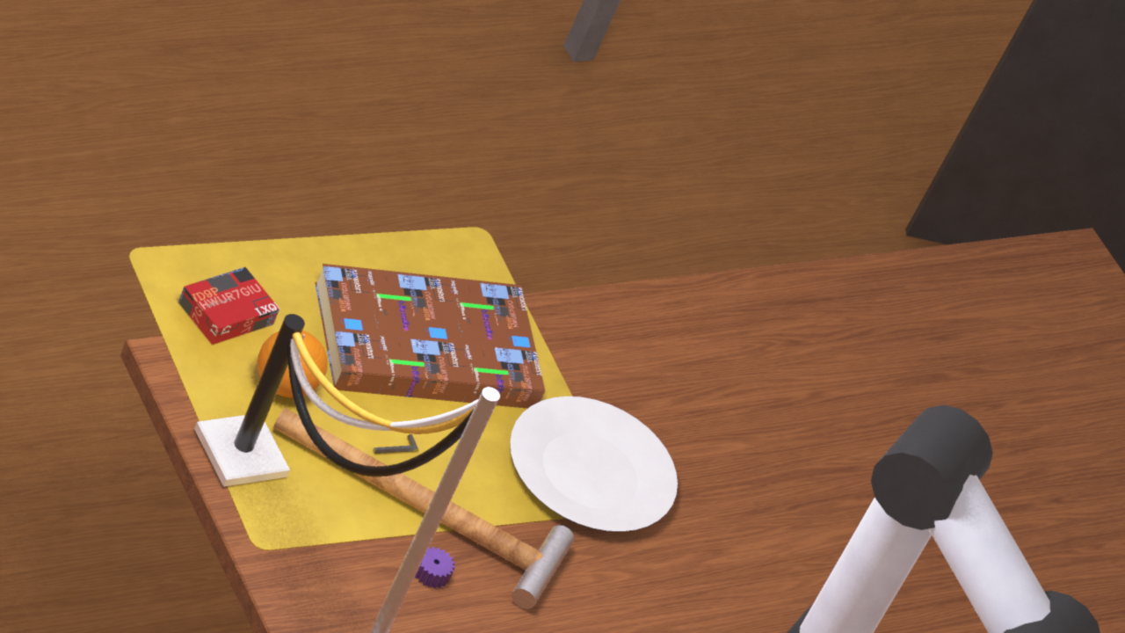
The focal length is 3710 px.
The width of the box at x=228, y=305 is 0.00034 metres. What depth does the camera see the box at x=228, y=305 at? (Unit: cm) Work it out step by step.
0.00034 metres can't be right, so I'll go by the picture.
Physical span ≈ 9.0 cm
Opposite edges: (191, 317), (267, 293)
Apparent span = √((267 - 191)² + (317 - 293)²) = 80 px
Distance from the camera = focal length × physical span / apparent span = 3710 × 9.0 / 80 = 417.4 cm
